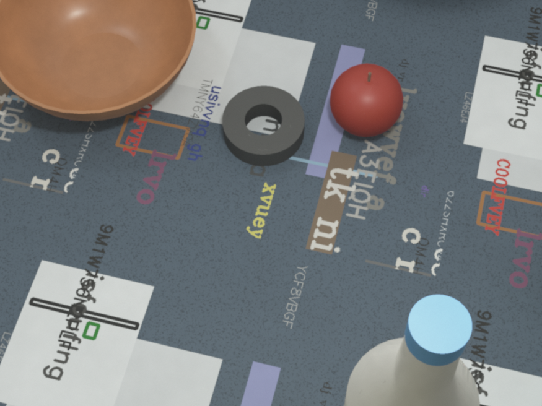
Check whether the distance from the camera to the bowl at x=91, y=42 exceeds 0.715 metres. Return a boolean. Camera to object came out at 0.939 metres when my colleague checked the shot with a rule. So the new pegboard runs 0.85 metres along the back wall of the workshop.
true
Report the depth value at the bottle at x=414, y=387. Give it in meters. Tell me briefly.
The camera is 0.525 metres from the bottle at x=414, y=387.
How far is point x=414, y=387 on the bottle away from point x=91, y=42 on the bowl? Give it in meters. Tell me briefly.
I get 0.534 metres.
